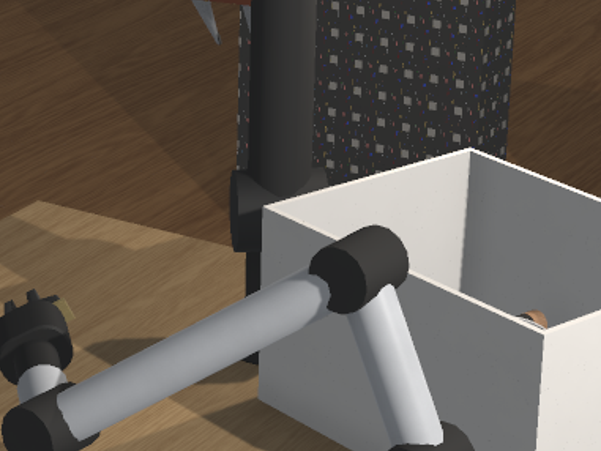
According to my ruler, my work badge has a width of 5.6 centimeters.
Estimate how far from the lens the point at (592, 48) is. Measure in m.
6.46

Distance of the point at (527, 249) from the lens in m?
2.53

